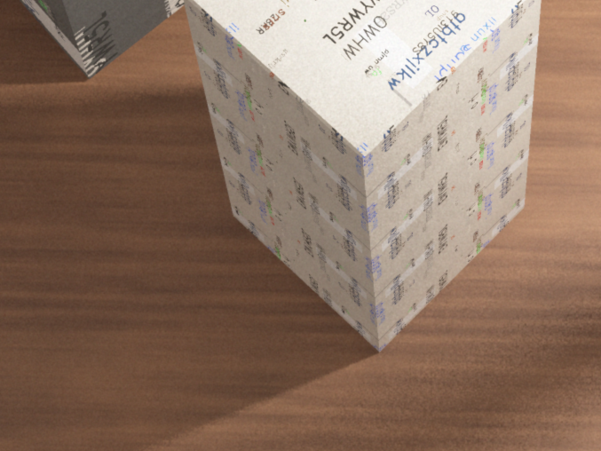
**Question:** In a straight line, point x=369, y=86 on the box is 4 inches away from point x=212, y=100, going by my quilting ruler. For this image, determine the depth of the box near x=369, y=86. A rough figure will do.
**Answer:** About 32 inches

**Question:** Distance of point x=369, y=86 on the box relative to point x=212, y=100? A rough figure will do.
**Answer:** 4 inches

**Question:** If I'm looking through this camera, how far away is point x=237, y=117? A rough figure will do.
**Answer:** About 35 inches

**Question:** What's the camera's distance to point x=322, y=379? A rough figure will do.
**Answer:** About 39 inches

